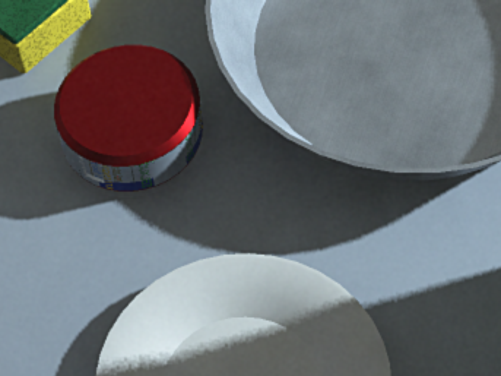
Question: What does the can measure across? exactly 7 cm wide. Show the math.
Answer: True size ~ 7.0 cm, as given
So the width is 7.0 cm.
